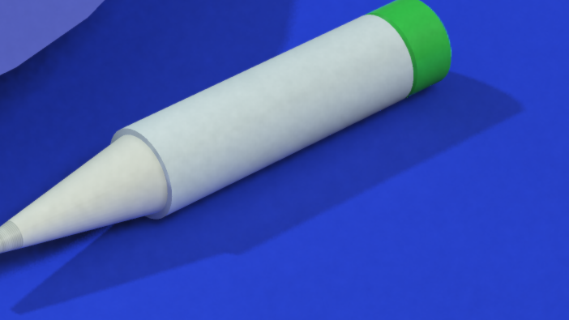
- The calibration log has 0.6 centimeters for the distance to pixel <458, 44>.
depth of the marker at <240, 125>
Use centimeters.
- around 59.6 centimeters
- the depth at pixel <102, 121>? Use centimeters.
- around 62.1 centimeters
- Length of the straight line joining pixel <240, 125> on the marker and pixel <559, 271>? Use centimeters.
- around 6.3 centimeters
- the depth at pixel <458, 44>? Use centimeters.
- About 64.6 centimeters, going by the photo. Is 0.6 centimeters a typo?
